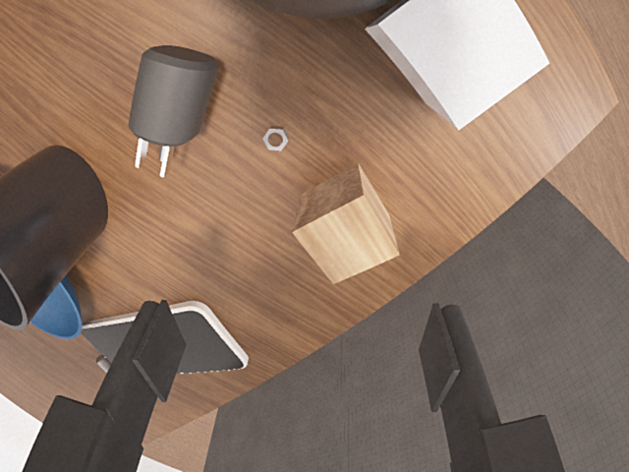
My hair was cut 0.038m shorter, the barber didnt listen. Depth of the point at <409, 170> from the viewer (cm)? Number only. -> 14.4
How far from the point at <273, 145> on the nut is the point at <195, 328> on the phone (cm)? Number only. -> 13.9
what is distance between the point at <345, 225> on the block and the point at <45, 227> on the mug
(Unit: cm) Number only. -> 13.5
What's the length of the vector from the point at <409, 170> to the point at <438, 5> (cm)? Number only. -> 8.1
